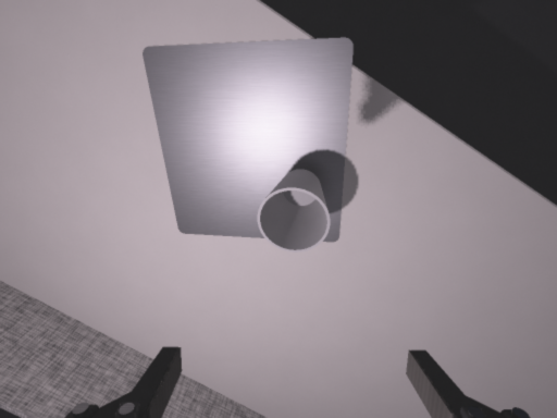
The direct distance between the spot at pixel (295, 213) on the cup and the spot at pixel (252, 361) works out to 360 mm.
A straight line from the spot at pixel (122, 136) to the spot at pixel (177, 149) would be 82 mm long.
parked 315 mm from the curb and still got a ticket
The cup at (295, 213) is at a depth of 393 mm.
